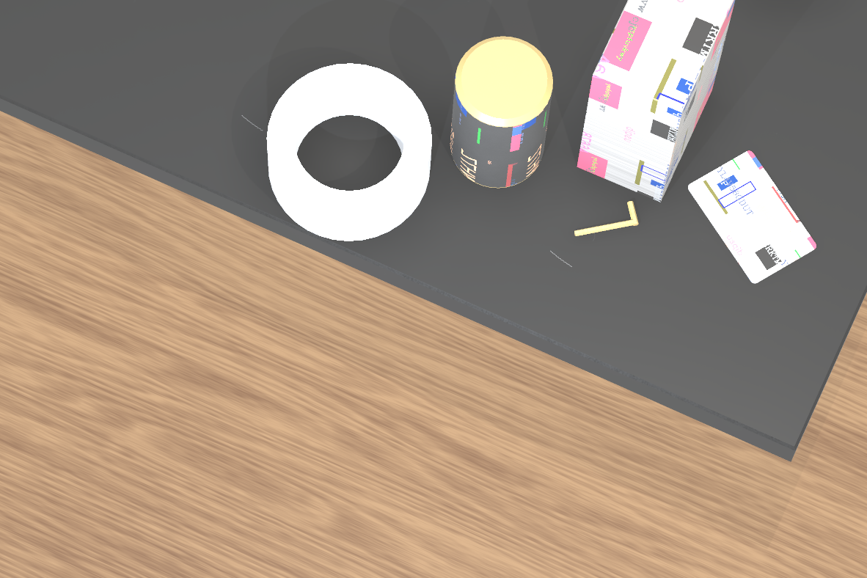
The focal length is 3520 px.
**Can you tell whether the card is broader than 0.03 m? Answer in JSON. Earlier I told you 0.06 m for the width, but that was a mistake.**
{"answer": true}

